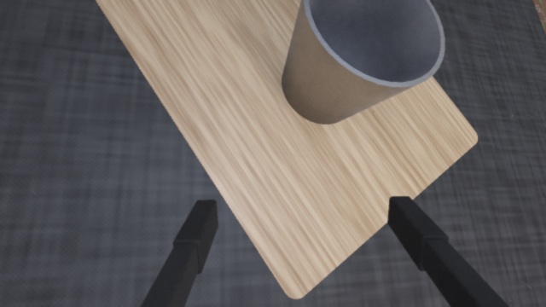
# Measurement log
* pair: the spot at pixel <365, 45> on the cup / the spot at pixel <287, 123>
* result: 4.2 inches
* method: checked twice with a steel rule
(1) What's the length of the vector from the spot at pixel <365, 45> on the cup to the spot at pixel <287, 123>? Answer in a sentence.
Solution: The straight-line distance between the spot at pixel <365, 45> on the cup and the spot at pixel <287, 123> is 4.2 inches.
